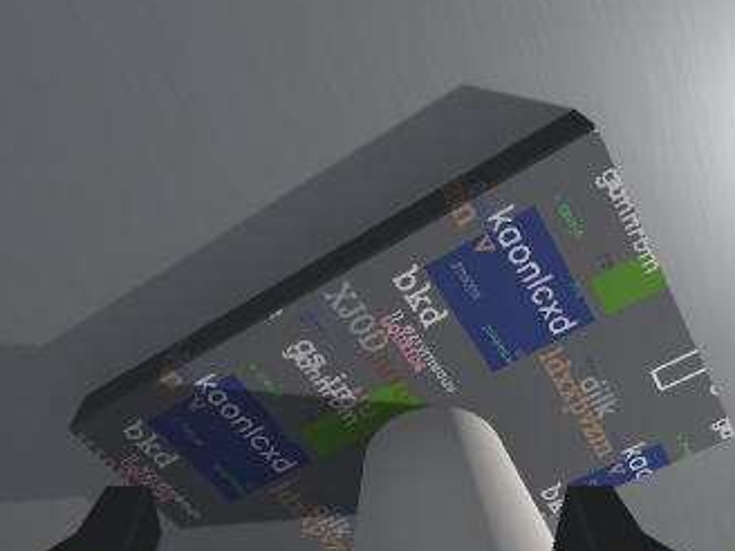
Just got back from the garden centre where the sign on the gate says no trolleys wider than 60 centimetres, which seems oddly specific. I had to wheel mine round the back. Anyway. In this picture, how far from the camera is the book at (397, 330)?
Approx. 22 centimetres
